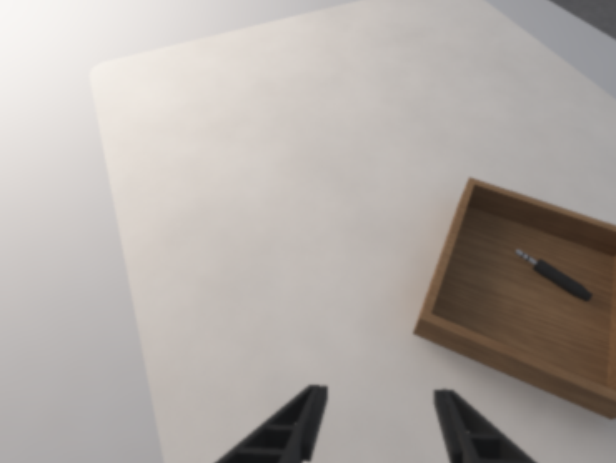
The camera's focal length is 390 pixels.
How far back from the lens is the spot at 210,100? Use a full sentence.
The camera sees the spot at 210,100 at a depth of 33.9 cm.

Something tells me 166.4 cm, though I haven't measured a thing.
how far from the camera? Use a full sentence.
In camera coordinates, the spot at 210,100 has a depth of 33.9 cm.

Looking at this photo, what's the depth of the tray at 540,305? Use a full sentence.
The depth at the tray at 540,305 is 21.8 cm.

